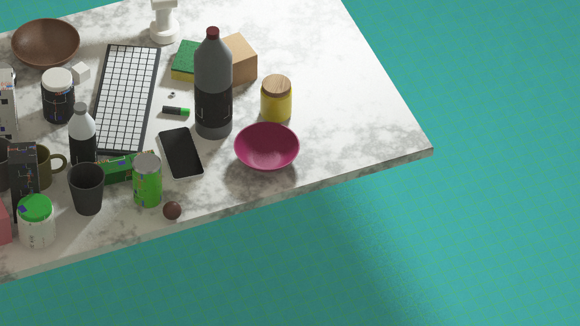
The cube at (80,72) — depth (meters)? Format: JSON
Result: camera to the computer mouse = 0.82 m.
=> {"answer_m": 5.25}
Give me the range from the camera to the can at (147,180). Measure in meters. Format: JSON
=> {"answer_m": 4.93}
